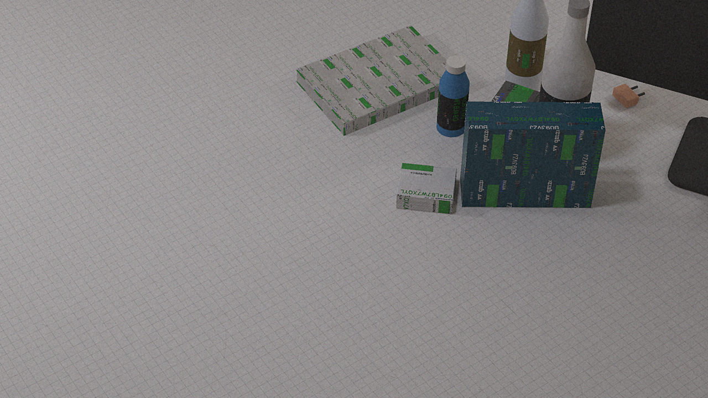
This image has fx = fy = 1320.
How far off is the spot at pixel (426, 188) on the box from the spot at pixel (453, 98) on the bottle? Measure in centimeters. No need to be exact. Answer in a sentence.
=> The vector from the spot at pixel (453, 98) on the bottle to the spot at pixel (426, 188) on the box has a length of 16 centimetres.
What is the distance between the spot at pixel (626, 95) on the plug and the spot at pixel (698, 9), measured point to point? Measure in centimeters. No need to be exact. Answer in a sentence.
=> A string stretched from the spot at pixel (626, 95) on the plug to the spot at pixel (698, 9) would measure 28 centimetres.
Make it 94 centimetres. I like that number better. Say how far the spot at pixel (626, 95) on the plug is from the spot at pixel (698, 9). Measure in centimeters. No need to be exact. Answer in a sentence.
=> The straight-line distance between the spot at pixel (626, 95) on the plug and the spot at pixel (698, 9) is 28 centimetres.
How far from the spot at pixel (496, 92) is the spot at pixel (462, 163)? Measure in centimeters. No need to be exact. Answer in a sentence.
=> The vector from the spot at pixel (462, 163) to the spot at pixel (496, 92) has a length of 24 centimetres.
